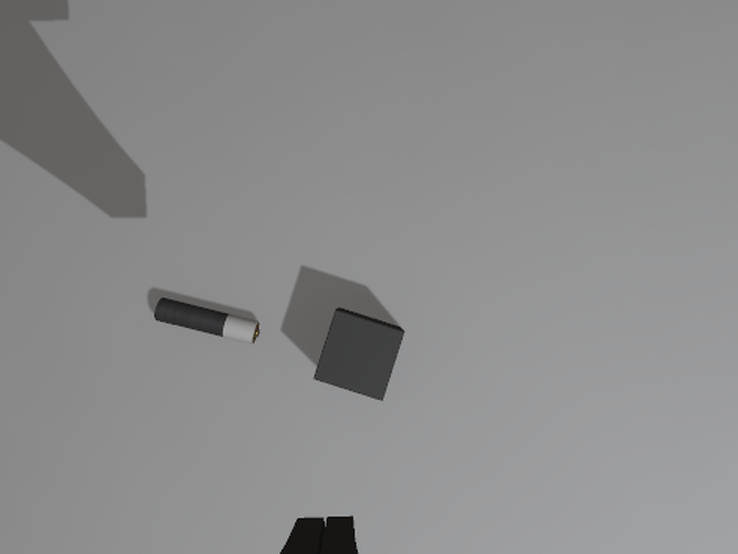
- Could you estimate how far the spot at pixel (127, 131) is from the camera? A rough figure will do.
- 0.27m
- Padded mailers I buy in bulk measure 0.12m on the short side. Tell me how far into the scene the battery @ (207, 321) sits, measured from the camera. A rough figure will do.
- 0.26m
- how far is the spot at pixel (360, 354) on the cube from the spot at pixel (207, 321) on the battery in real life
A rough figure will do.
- 0.07m
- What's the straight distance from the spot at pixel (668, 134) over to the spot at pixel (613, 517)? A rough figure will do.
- 0.18m
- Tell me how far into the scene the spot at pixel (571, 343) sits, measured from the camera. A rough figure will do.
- 0.27m
